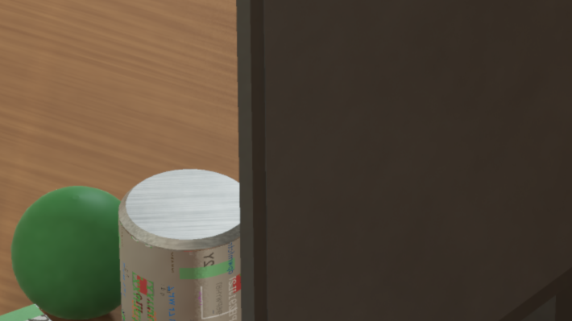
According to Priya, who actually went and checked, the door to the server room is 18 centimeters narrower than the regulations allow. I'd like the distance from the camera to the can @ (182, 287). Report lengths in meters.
2.19
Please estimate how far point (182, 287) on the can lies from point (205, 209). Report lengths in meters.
0.04
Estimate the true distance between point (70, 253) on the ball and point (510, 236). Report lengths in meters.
0.31
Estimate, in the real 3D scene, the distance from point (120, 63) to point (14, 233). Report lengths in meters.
0.26
